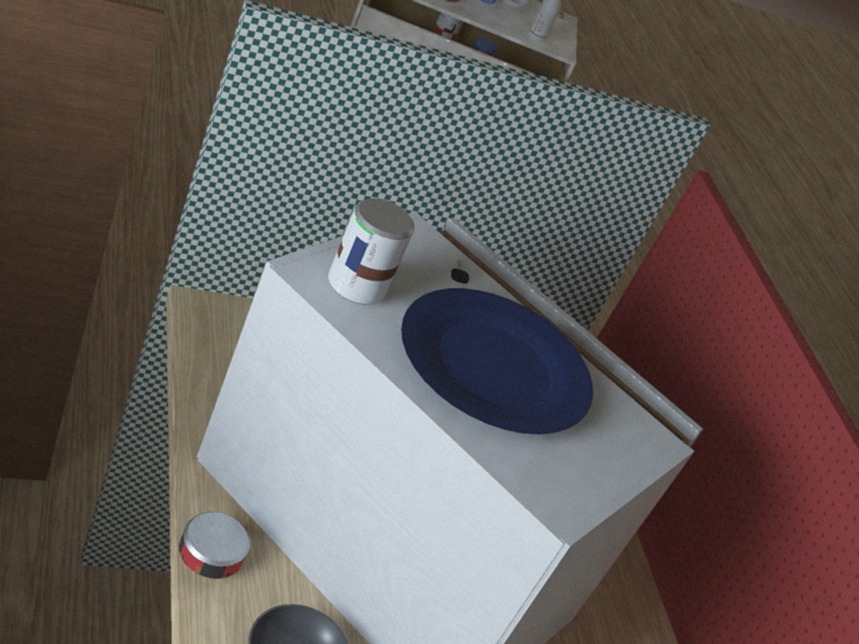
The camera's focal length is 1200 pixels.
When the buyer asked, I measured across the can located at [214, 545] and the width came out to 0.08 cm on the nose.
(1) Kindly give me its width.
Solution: I think there's been a mix-up: it looks like 0.08 m, not 0.08 cm.
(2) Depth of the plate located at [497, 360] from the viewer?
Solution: 1.45 m
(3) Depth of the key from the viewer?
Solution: 1.56 m
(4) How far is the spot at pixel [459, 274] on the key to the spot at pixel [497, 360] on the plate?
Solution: 0.16 m
